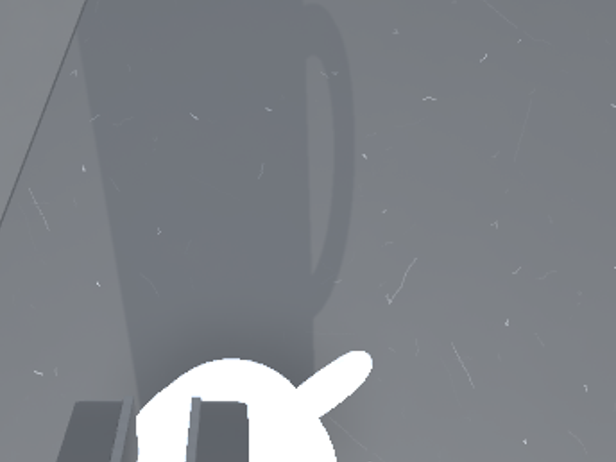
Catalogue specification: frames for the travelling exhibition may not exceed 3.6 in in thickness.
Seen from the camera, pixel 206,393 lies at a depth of 17.6 in.
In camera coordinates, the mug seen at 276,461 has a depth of 17.6 in.
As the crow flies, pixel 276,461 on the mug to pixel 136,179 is 6.7 in.
